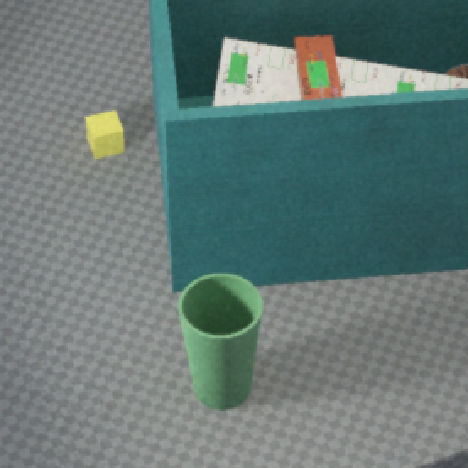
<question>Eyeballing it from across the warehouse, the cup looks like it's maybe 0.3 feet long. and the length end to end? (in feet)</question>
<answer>0.4</answer>
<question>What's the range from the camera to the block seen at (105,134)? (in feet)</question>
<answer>7</answer>
